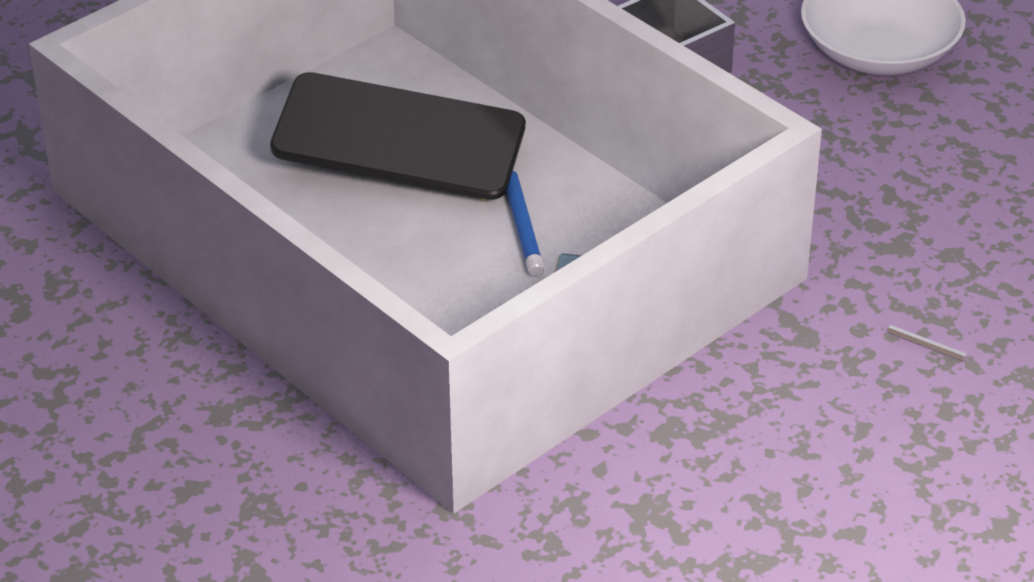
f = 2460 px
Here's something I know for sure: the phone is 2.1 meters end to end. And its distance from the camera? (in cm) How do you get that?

2.1 meters can't be right, so I'll go by the picture.
True size: about 16.0 cm
Edge pixels: (281, 112), (516, 158)
Size in pixels = sqrt((516 - 281)^2 + (158 - 112)^2) = 239 px
Distance = focal length * true size / size in pixels = 2460 * 16.0 / 239 = 164.7 cm
